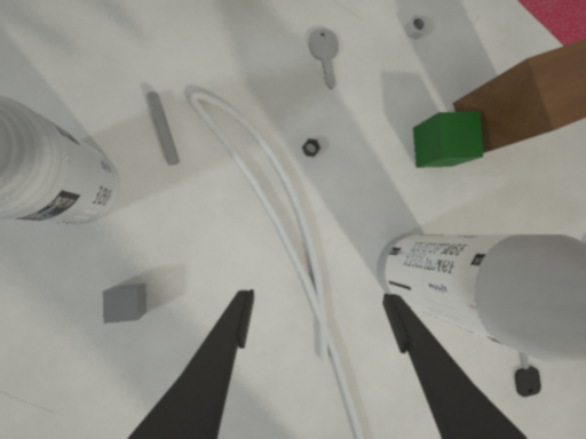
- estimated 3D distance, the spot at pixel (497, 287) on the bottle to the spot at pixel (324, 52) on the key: 21.7 centimeters
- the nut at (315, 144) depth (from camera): 25.3 centimeters
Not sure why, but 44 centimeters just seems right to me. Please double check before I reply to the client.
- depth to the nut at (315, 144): 25.3 centimeters
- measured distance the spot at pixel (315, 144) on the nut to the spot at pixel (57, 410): 26.4 centimeters
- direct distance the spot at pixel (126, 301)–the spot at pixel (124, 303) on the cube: 0.2 centimeters
